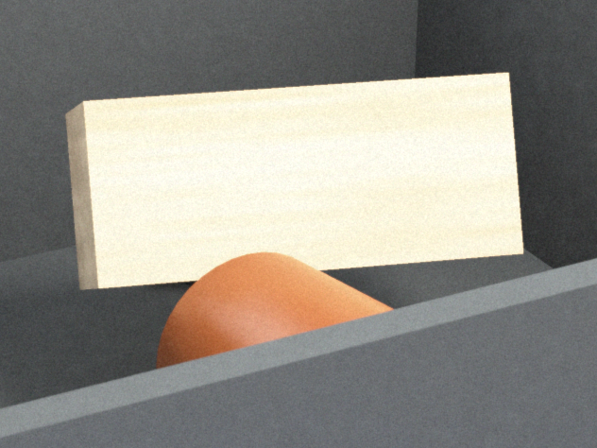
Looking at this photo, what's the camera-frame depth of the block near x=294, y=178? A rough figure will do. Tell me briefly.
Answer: The block near x=294, y=178 is at a depth of 72 cm.
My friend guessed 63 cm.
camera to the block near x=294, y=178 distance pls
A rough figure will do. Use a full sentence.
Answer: The camera is separated from the block near x=294, y=178 by 72 cm.
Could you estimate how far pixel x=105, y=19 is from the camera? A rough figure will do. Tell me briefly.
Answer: The z-distance from the camera to pixel x=105, y=19 is 83 cm.
